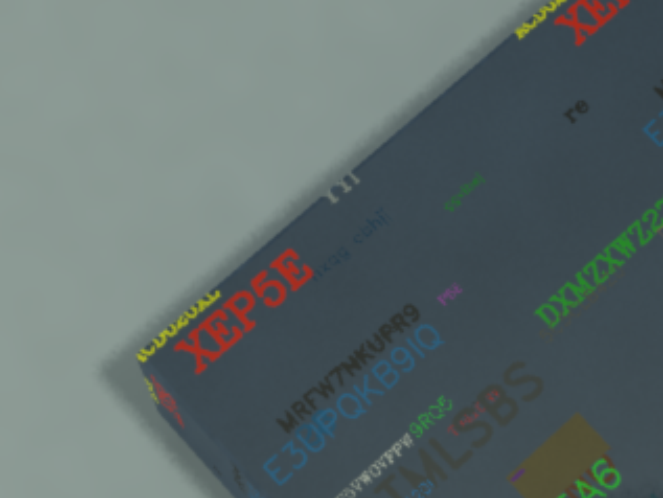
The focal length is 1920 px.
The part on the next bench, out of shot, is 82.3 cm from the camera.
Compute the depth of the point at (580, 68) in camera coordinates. It's about 30.3 cm away.
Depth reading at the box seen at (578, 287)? Somewhere near 29.3 cm.
